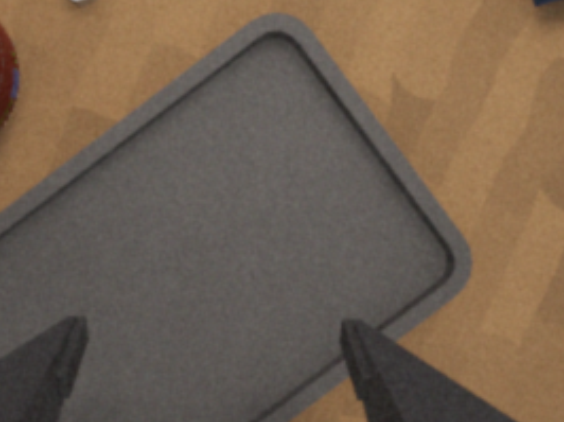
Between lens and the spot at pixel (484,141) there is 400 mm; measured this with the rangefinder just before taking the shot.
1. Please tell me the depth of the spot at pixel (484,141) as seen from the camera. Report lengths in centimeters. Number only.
40
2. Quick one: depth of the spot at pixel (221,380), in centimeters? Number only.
36.9
